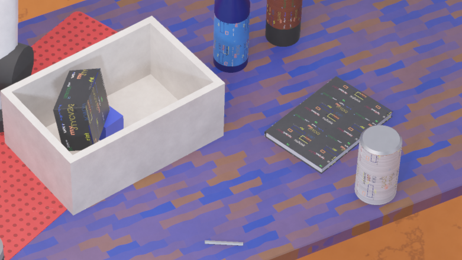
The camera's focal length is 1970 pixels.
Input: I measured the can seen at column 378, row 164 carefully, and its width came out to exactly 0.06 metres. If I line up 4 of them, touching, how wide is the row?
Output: 0.24 metres
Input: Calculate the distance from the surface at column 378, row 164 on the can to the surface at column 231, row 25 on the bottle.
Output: 0.36 metres
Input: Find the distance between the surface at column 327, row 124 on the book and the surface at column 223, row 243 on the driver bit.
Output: 0.29 metres
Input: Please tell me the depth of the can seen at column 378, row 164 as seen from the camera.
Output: 2.86 metres
